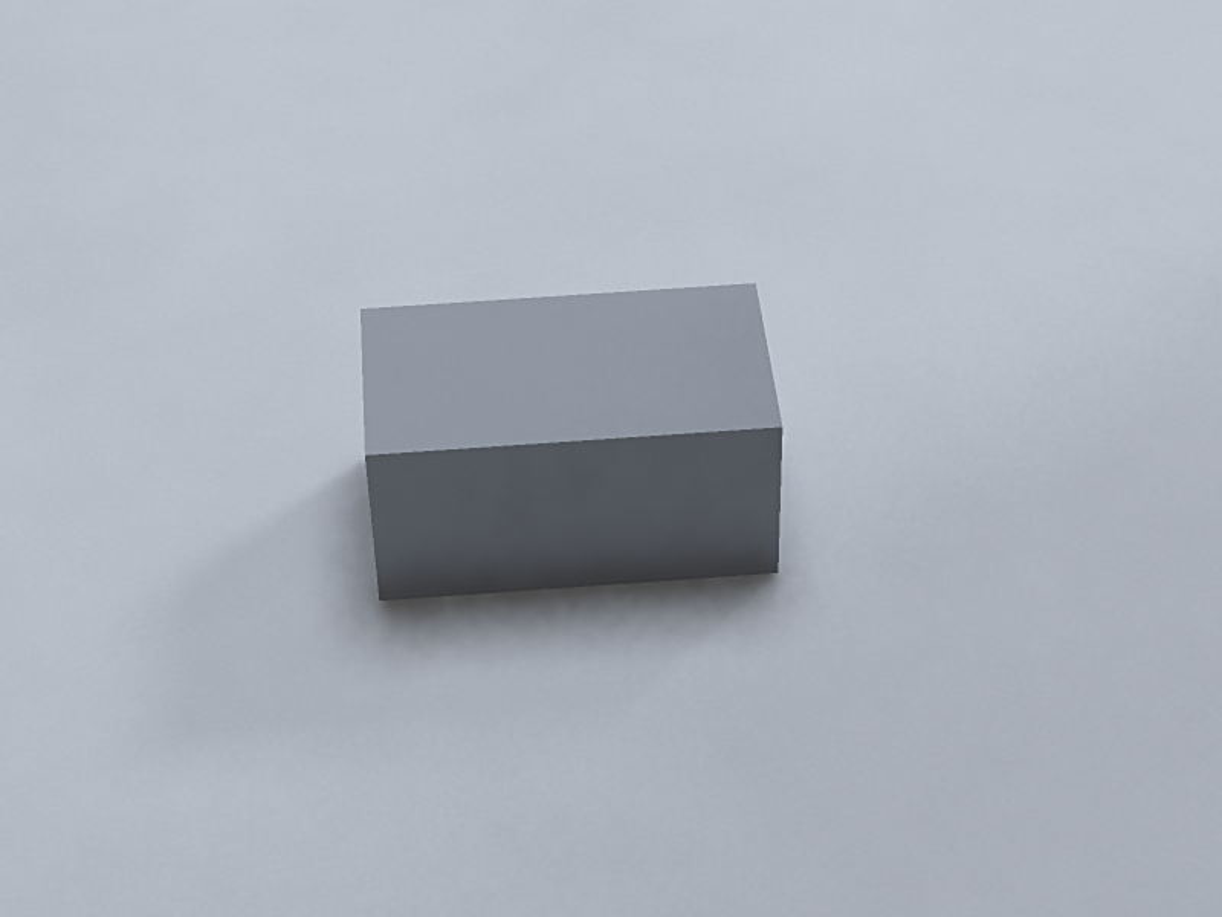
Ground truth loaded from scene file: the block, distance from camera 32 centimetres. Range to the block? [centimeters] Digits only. 32
